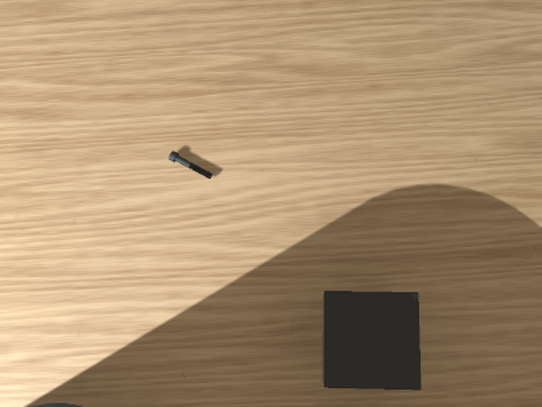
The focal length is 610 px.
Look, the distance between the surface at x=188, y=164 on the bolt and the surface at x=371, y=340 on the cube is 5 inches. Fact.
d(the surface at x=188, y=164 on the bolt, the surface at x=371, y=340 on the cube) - 5 inches
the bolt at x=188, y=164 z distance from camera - 12 inches
